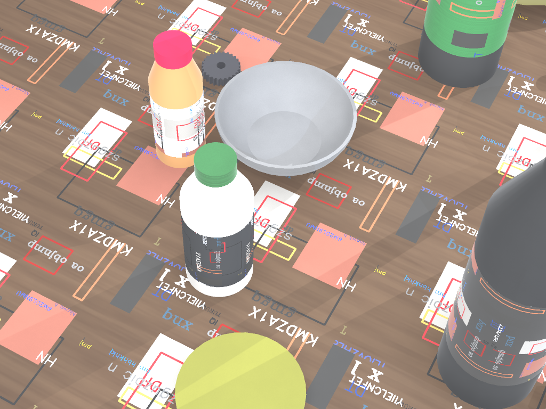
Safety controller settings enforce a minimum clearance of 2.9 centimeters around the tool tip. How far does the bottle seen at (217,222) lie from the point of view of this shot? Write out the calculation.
Physical span ≈ 5.2 cm
Edge pixels: (181, 219), (253, 219)
Span in the image = 253 - 181 = 72 px
Focal length ≈ 980 px
Distance = focal length · physical span / span in the image = 980 · 5.2 / 72 = 70.8 cm
